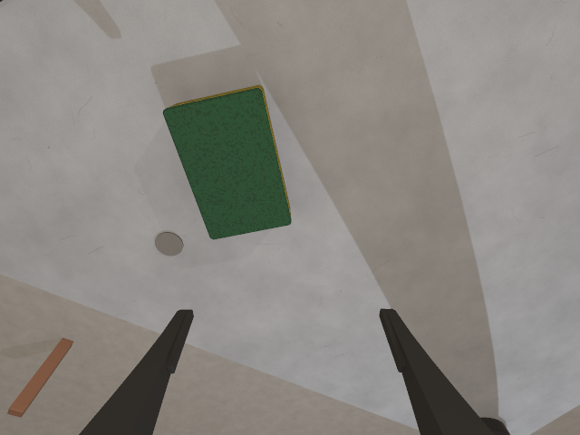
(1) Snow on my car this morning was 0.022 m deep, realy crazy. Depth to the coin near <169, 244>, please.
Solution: Around 0.271 m.
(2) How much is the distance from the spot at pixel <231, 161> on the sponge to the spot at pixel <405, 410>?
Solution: Around 0.391 m.
